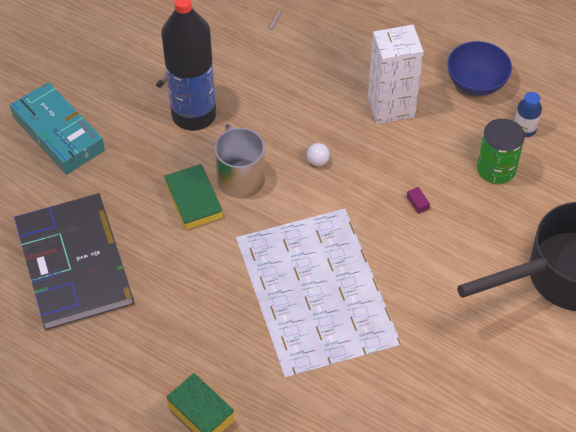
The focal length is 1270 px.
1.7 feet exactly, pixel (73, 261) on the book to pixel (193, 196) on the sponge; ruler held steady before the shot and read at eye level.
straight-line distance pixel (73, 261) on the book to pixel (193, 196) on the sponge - 1.7 feet
